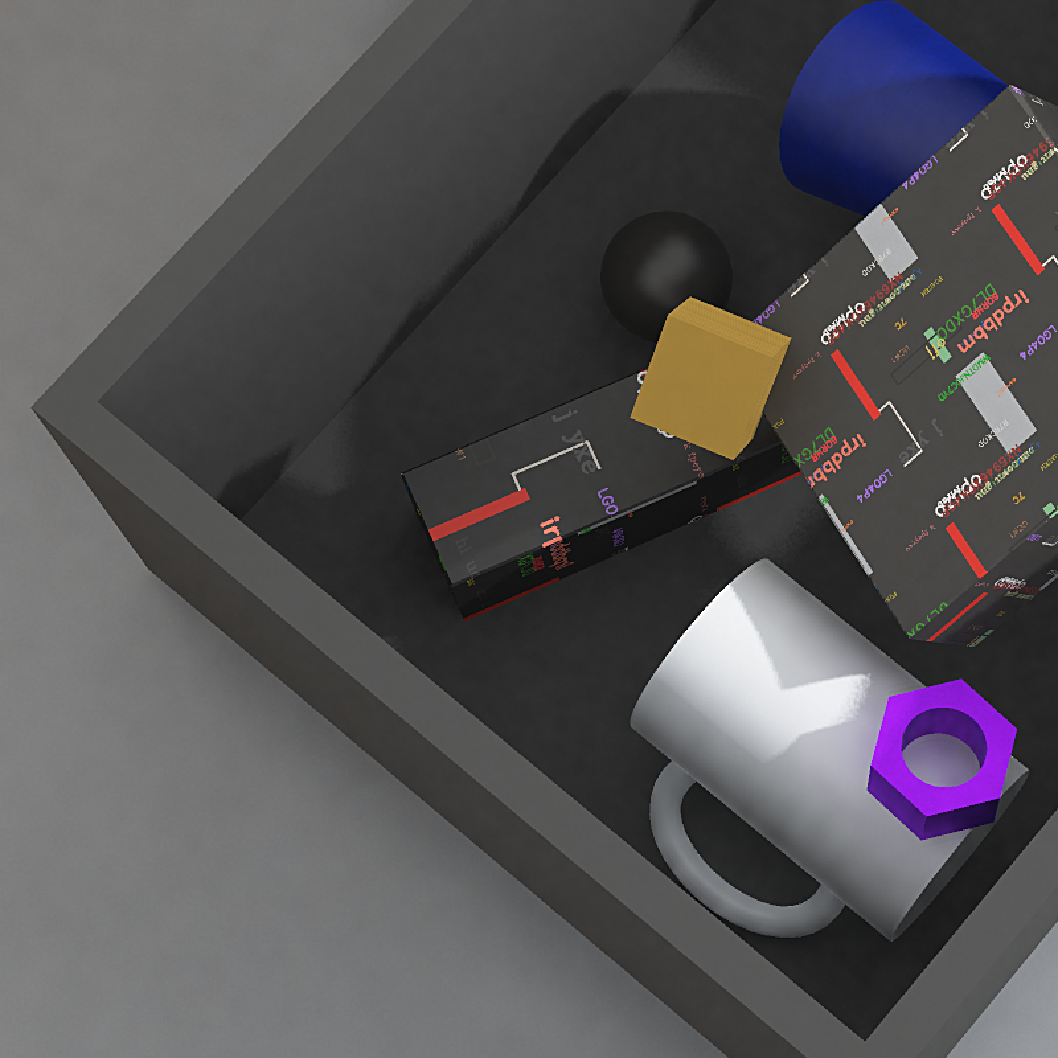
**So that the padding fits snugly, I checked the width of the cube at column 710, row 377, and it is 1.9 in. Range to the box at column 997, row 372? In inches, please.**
about 49.8 in

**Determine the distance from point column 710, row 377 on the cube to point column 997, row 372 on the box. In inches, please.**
about 4.5 in

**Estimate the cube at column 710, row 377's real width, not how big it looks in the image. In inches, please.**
1.9 in

